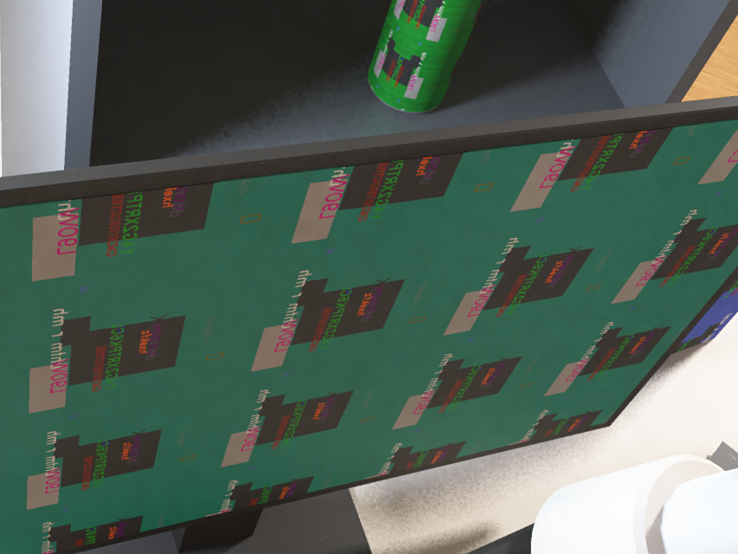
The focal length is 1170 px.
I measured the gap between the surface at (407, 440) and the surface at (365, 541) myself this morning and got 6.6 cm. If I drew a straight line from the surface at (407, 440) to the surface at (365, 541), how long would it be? 6.6 cm.
